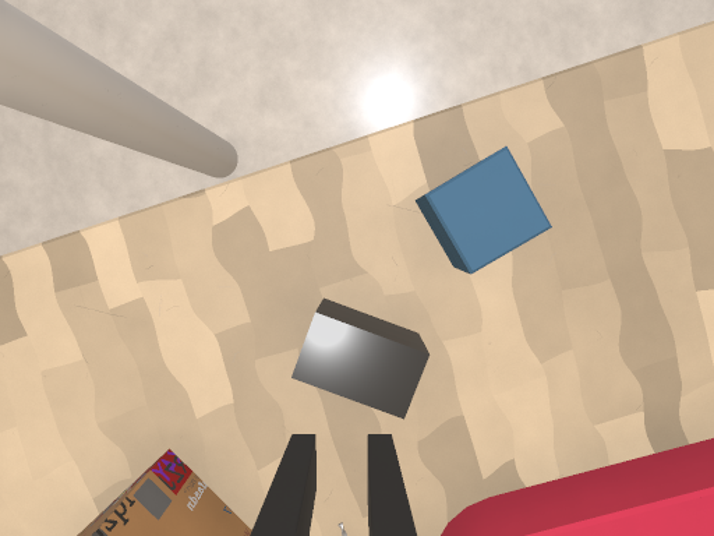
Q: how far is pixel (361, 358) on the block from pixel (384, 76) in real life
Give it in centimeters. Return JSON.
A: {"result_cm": 93.6}
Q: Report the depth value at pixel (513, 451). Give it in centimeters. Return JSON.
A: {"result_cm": 26.2}
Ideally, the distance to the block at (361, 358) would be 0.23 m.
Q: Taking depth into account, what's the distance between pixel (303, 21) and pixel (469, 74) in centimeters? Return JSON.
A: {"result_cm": 40}
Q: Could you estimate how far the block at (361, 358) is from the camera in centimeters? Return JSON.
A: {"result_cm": 21.4}
